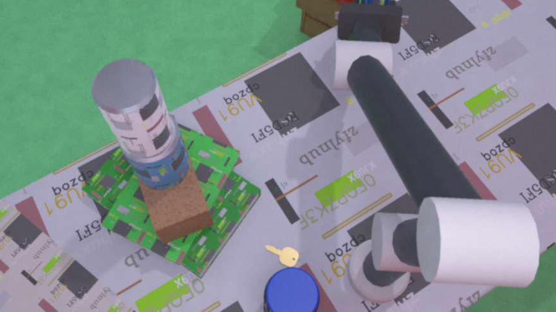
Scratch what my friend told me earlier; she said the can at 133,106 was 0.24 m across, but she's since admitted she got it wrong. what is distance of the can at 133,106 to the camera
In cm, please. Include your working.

True size ≈ 6.2 cm
Edges: (106, 121), (161, 94)
Size in the image = √((161 − 106)² + (121 − 94)²) = 61 px
Focal length ≈ 530 px
Depth = focal length × true size ÷ size in the image = 530 × 6.2 ÷ 61 = 53.9 cm
